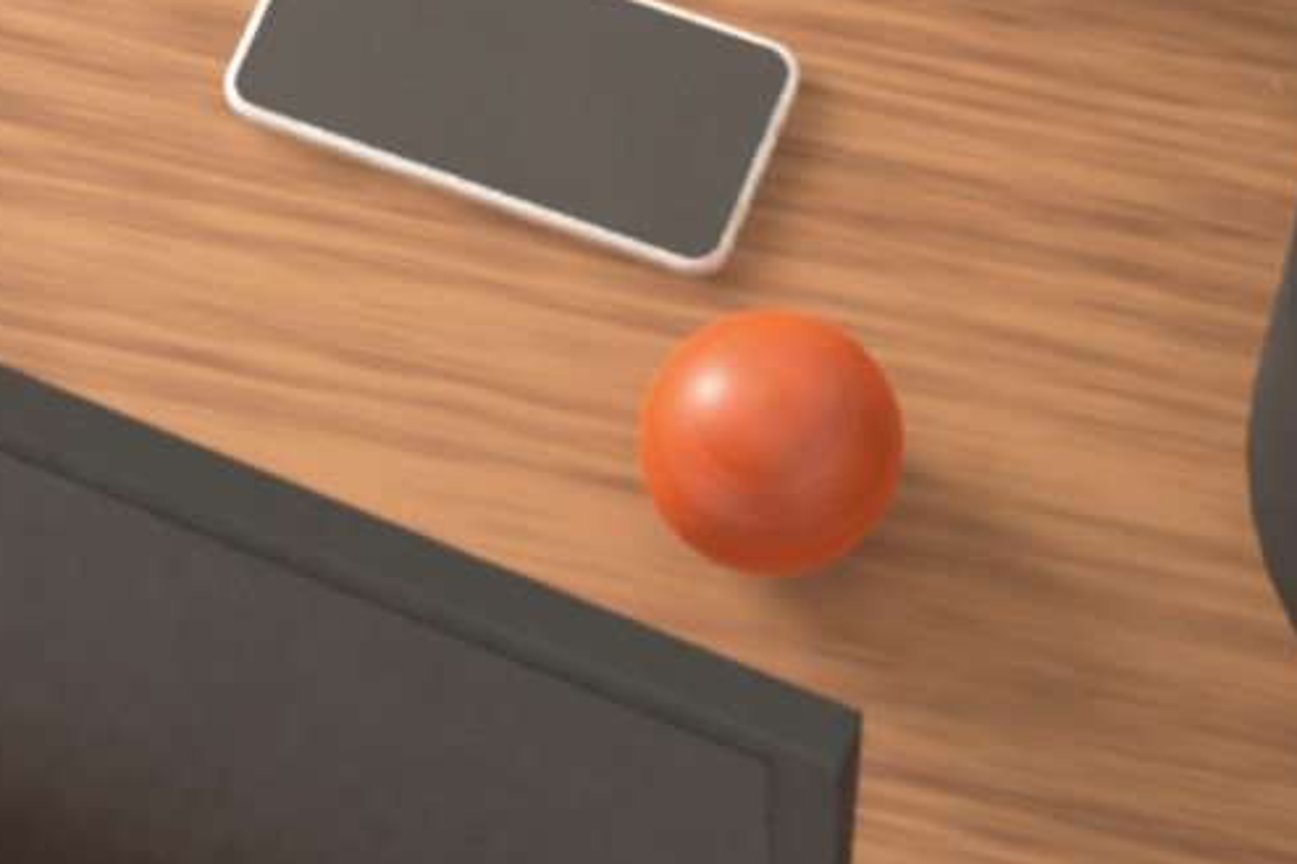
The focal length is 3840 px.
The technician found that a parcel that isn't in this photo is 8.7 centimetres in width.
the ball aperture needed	6.6 centimetres
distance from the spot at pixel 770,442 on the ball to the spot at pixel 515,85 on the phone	15 centimetres
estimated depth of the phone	102.2 centimetres
